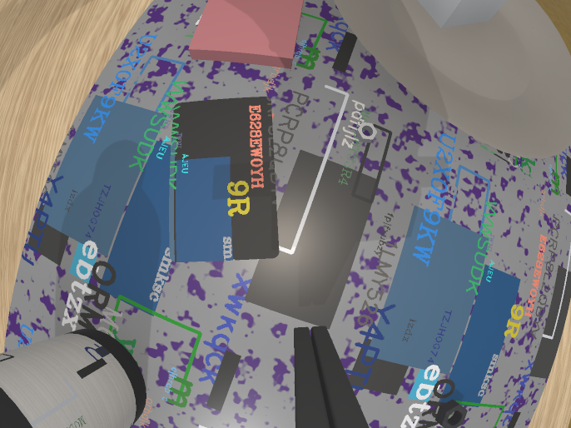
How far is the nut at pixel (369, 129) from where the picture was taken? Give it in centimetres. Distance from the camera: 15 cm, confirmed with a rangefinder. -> 15 cm
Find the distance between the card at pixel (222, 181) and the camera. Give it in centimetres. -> 14.3 cm
